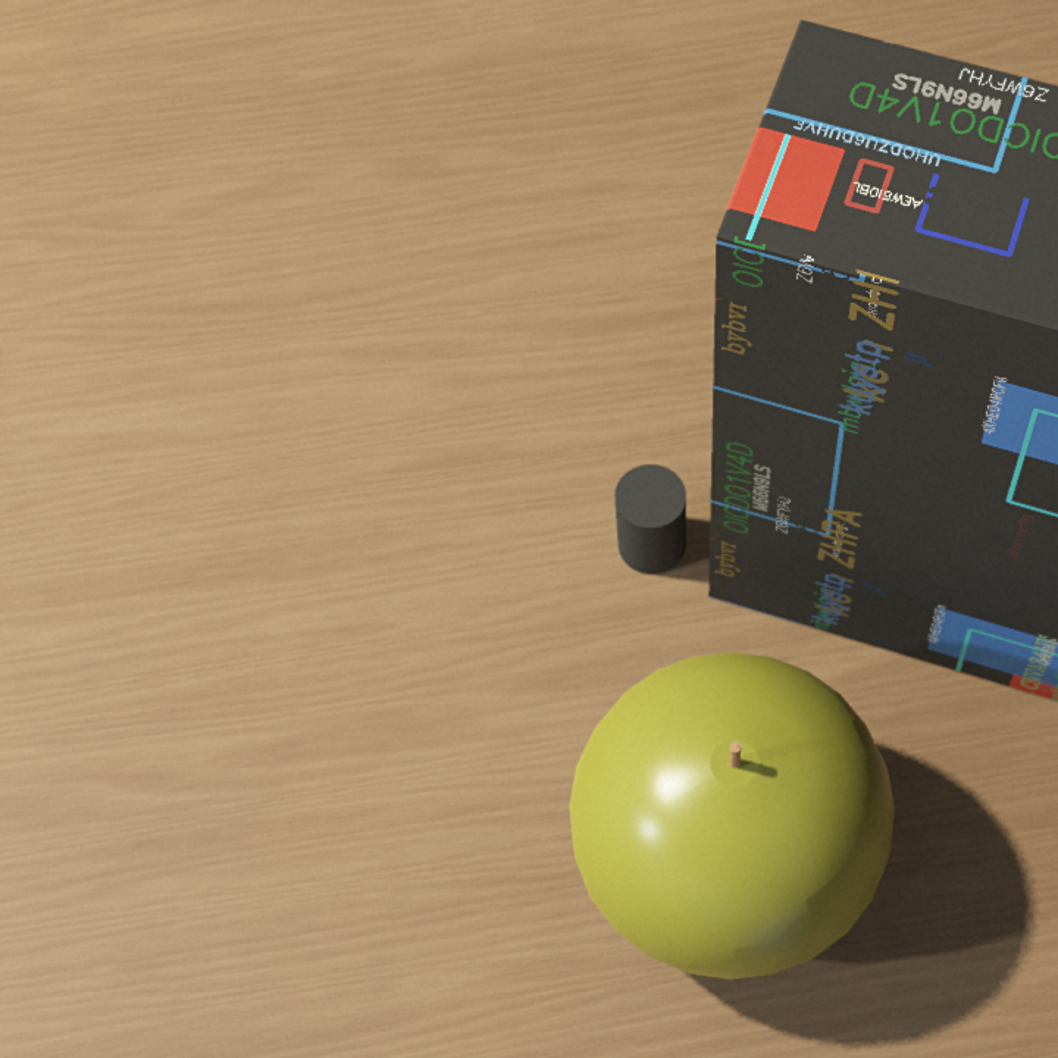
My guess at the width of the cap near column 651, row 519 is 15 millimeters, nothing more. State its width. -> About 18 millimeters
